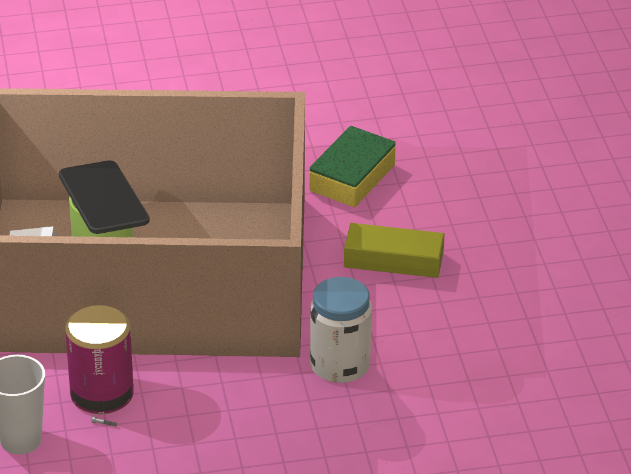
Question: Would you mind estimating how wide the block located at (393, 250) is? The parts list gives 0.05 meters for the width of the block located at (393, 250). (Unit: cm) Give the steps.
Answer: True size = 5.0 cm (given)
No estimate is needed, so the answer is 5.0 cm.
